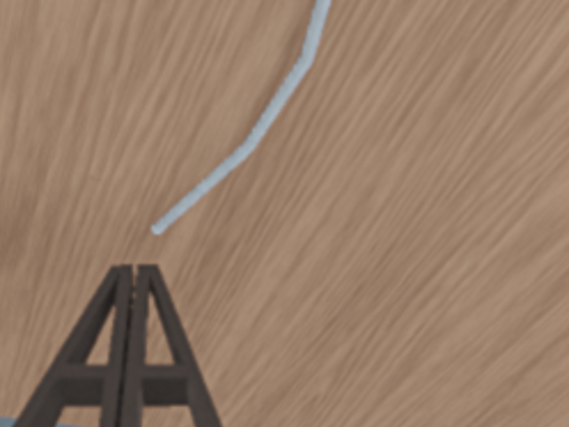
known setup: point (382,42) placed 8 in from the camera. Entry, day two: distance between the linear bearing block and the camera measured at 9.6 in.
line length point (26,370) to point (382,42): 9 in
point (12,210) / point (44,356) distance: 4 in
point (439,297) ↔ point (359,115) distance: 5 in
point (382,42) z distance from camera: 8 in
